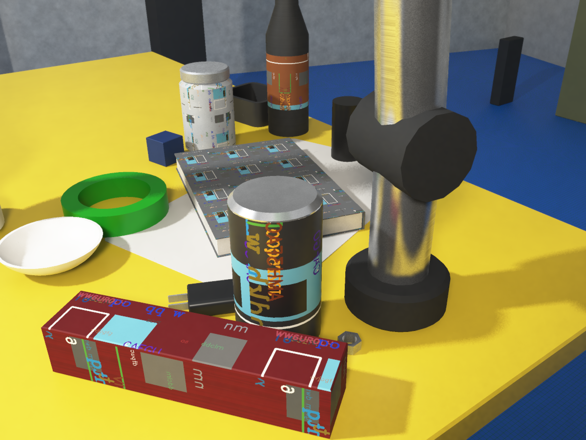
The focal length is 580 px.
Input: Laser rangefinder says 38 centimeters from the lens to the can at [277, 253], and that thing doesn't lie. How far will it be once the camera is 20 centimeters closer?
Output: 18 centimeters.
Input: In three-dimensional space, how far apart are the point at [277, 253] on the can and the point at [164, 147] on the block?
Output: 39.7 centimeters.
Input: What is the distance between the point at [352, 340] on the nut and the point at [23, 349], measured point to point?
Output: 24.9 centimeters.
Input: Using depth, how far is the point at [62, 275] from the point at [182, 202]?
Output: 16.7 centimeters.
